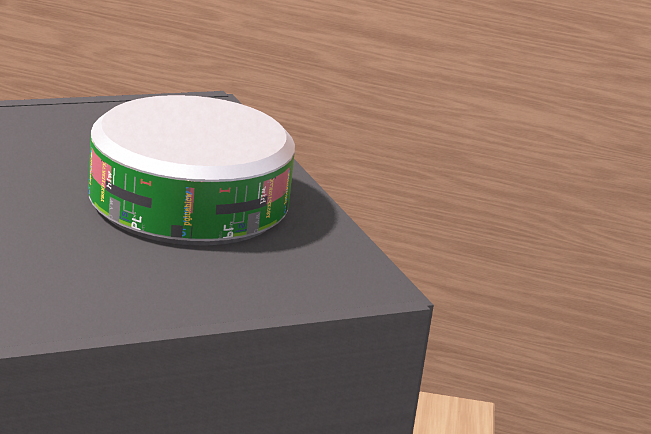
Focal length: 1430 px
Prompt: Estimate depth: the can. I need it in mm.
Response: Roughly 561 millimeters

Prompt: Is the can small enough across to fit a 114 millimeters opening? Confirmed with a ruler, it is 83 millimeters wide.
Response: Yes

